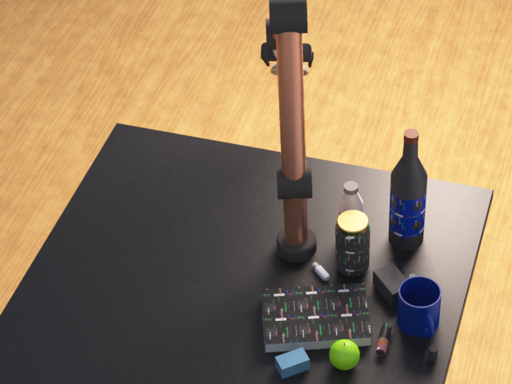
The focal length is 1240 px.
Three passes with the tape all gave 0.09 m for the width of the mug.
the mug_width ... 0.09 m
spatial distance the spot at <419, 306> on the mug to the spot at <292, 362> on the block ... 0.33 m
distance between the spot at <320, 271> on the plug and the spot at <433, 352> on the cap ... 0.35 m
